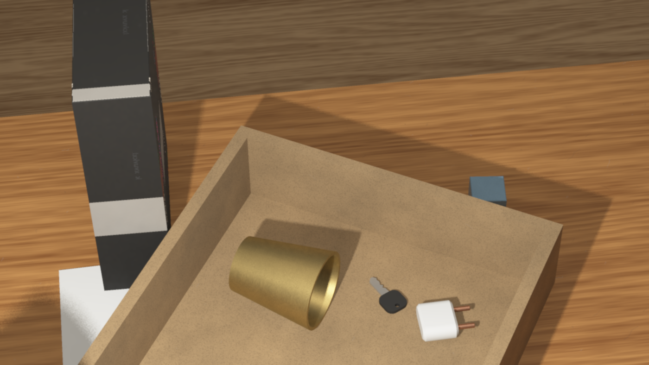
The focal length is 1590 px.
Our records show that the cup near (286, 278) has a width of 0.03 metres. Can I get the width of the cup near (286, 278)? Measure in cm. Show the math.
Actual span = 3.0 cm (as stated)
Answer: 3.0 cm
